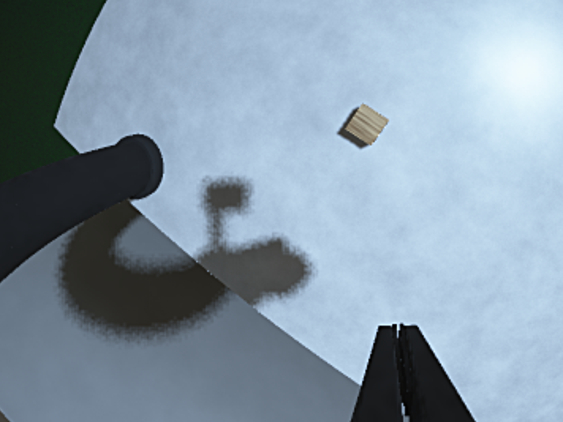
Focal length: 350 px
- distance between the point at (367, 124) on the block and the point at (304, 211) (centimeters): 13.3
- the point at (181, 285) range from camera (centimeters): 74
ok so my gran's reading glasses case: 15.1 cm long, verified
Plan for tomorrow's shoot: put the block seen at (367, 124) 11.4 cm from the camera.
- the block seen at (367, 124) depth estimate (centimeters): 33.9
